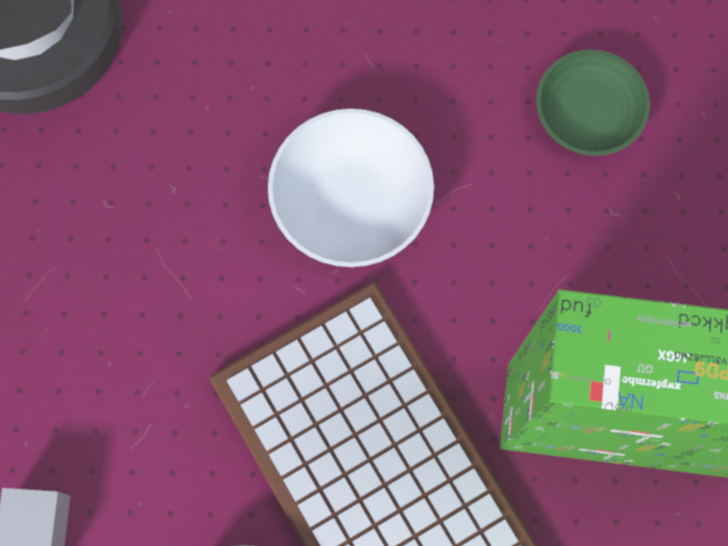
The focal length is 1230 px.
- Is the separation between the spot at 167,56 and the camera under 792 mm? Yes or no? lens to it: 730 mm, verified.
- yes
